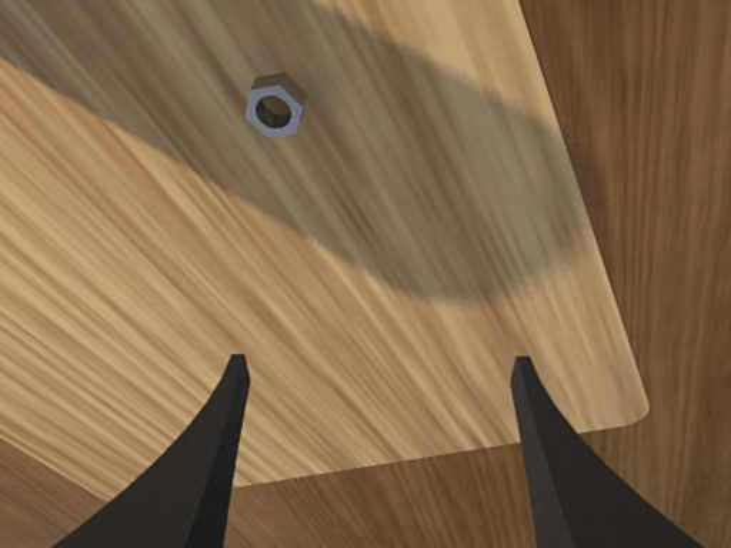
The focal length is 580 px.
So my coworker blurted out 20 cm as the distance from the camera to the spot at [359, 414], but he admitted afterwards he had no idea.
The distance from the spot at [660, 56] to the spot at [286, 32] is 10 cm.
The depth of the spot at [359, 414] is 30 cm.
